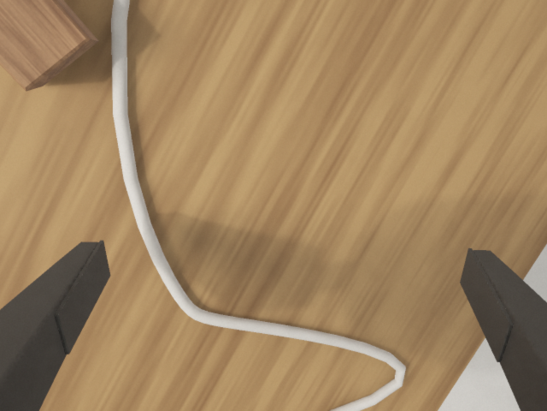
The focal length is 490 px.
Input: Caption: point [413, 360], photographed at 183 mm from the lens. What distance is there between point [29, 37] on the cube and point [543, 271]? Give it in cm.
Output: roughly 18.6 cm
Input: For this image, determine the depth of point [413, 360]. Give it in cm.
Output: 18.3 cm
